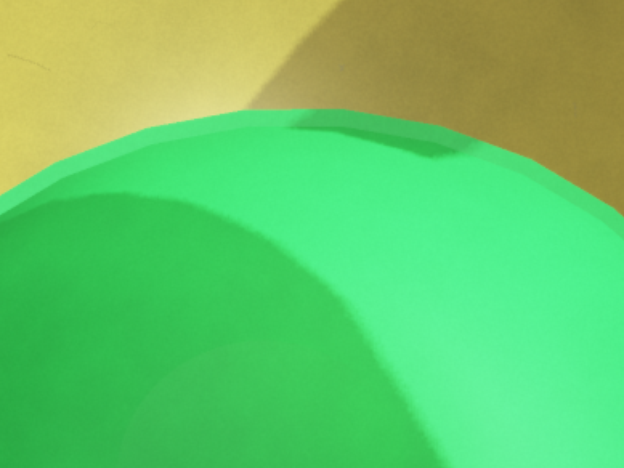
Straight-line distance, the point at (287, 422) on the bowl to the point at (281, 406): 0.5 centimeters.
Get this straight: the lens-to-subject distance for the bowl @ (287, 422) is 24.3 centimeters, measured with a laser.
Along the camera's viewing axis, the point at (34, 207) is 16.8 centimeters out.
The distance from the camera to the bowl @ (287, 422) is 24.3 centimeters.
